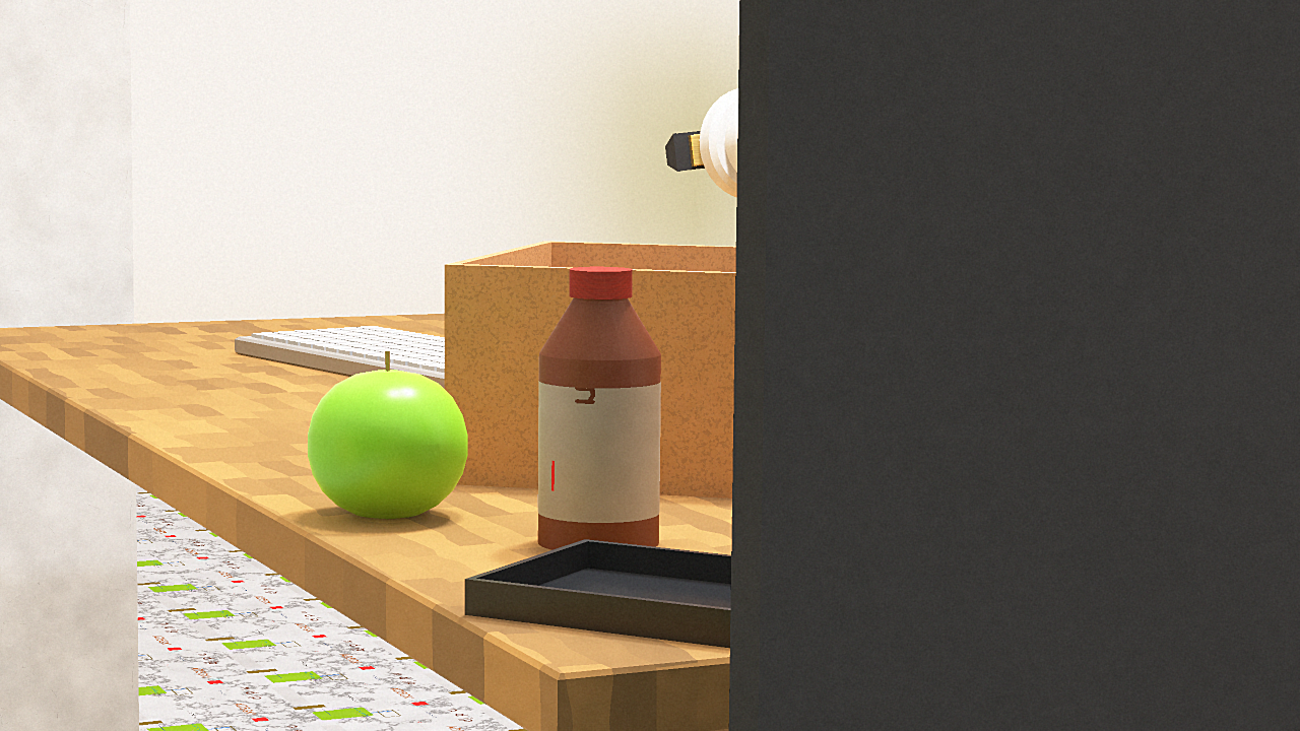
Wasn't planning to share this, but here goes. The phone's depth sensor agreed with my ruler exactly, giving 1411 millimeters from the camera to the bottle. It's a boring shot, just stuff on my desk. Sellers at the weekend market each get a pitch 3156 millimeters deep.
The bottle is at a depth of 1411 millimeters.
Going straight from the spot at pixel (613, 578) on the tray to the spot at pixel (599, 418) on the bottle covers 111 millimeters.
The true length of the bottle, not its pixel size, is 151 millimeters.
